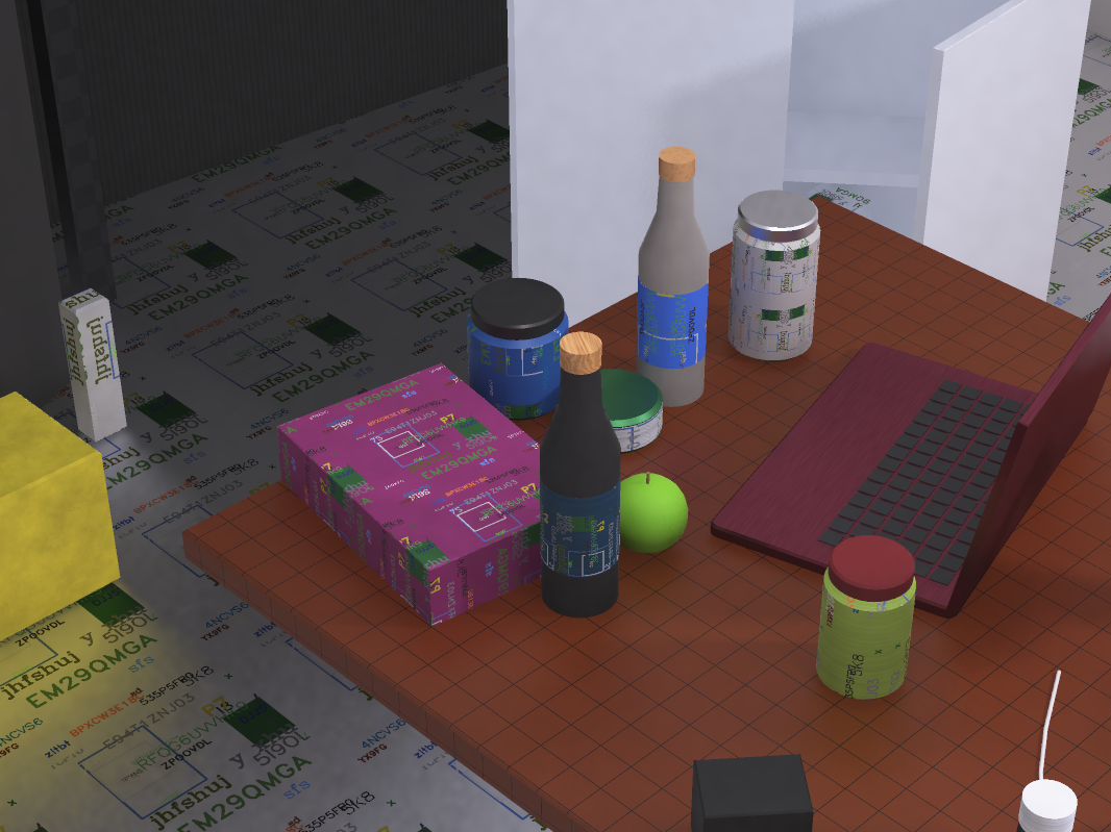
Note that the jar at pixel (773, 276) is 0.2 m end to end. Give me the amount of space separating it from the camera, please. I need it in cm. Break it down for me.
True size ~ 20.0 cm (your figure)
Edge pixels: (770, 362), (778, 191)
Apparent size = sqrt((778 - 770)**2 + (362 - 191)**2) = 171 px
Focal length ~ 2180 px
Distance from the camera = focal length * true size / apparent size = 2180 * 20.0 / 171 = 255.0 cm
